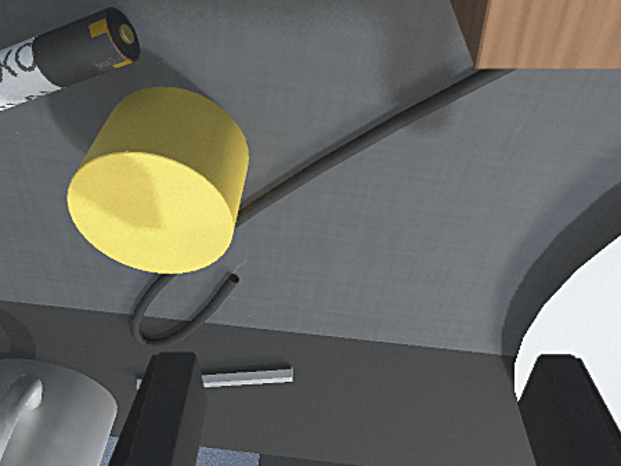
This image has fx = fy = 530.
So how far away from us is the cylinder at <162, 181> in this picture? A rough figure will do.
approx. 14 cm
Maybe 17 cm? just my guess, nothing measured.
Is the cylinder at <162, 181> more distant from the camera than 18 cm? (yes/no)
no
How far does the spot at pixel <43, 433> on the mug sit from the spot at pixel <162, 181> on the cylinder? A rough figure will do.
approx. 17 cm
